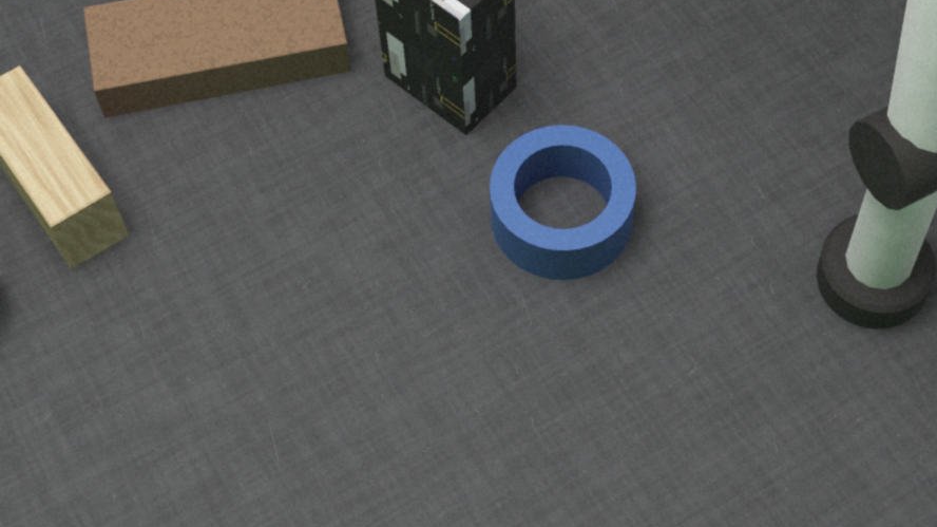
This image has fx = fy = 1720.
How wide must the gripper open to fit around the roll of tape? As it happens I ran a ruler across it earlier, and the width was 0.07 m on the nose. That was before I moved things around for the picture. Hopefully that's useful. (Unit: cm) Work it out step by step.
Actual span = 7.0 cm, as given
Answer: 7.0 cm
